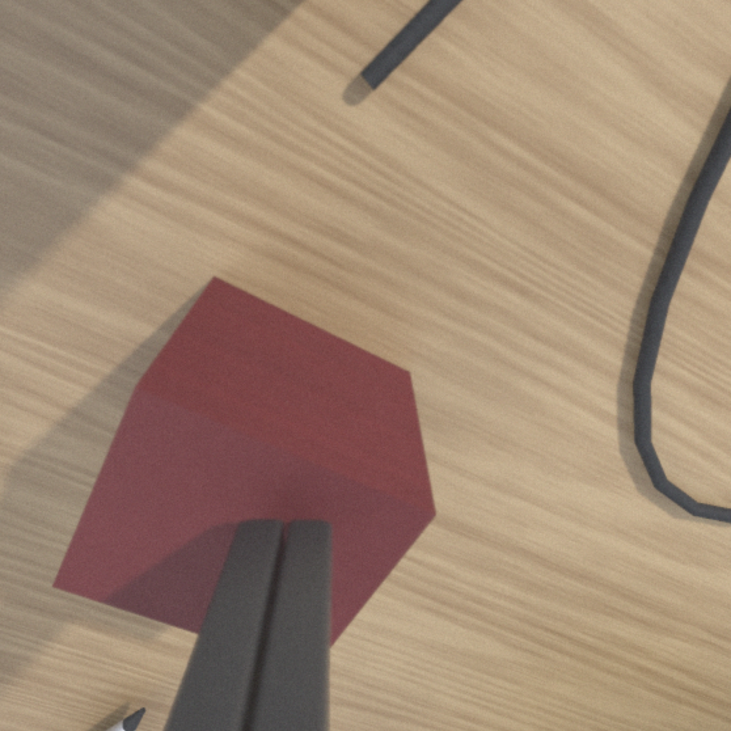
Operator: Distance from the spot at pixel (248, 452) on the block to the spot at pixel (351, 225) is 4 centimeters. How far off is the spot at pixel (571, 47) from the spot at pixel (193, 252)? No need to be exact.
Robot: 6 centimeters
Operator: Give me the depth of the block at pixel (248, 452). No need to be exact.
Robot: That's 6 centimeters.
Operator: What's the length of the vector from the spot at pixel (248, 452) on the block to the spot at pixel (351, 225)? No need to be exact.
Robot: Straight line: 4 centimeters.
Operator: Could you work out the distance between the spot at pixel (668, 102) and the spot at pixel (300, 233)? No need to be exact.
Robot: I get 5 centimeters.
